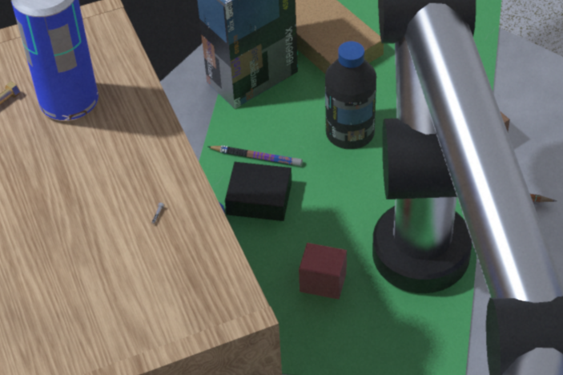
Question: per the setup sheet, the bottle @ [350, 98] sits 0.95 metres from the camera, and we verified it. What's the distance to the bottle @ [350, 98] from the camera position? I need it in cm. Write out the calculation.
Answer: Depth ≈ 95.0 cm (given)
There's nothing to calculate: the depth is 95.0 cm.
